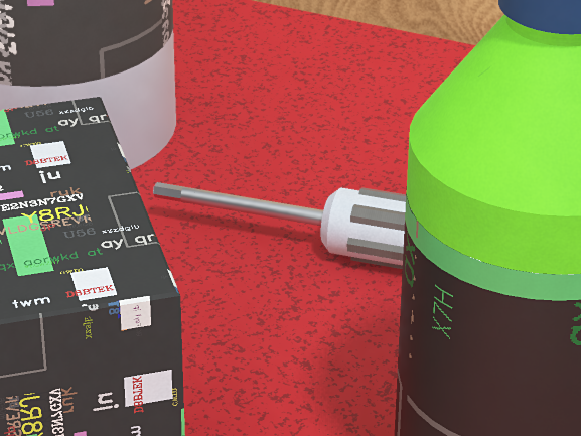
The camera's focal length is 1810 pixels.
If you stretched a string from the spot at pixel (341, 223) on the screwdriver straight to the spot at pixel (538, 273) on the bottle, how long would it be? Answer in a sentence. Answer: Measured point to point, the spot at pixel (341, 223) on the screwdriver and the spot at pixel (538, 273) on the bottle are 0.167 m apart.
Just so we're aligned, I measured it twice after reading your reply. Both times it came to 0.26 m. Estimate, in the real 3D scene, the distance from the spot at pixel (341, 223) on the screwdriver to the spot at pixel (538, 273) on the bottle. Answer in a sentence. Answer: Going straight from the spot at pixel (341, 223) on the screwdriver to the spot at pixel (538, 273) on the bottle covers 0.26 m.
